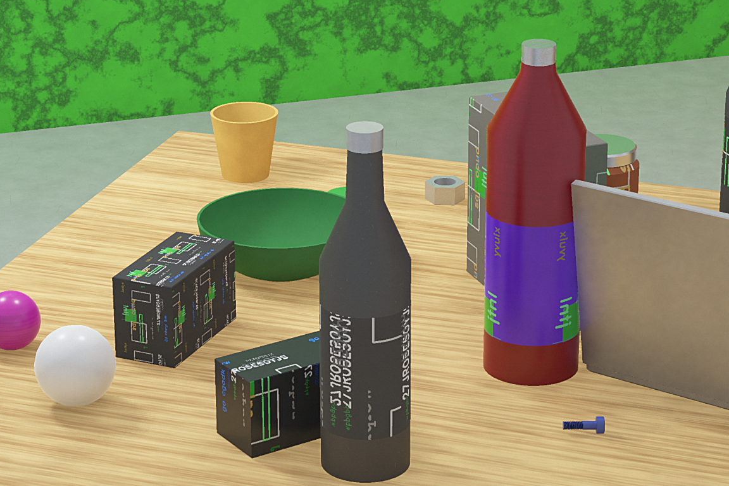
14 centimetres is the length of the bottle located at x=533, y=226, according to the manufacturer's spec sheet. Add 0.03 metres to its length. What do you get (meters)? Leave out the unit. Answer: 0.17
